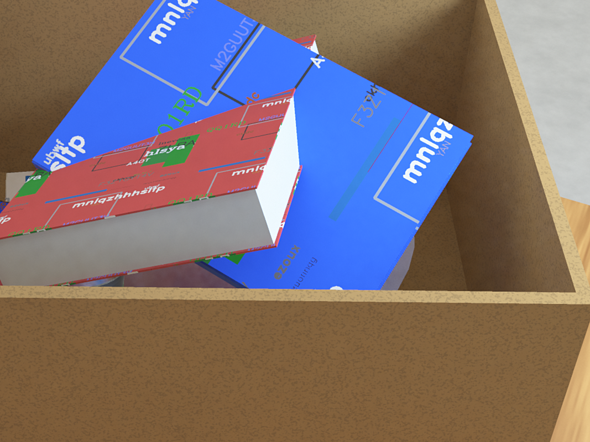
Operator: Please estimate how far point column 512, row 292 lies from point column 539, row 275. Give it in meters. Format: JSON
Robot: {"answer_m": 0.069}
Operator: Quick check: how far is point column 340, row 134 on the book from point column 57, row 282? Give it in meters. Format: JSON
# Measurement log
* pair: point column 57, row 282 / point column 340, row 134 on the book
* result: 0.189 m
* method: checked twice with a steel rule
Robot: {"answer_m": 0.189}
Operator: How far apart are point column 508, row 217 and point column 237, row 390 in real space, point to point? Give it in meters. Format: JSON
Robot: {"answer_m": 0.219}
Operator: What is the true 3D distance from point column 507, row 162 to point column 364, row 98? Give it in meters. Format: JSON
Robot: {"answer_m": 0.104}
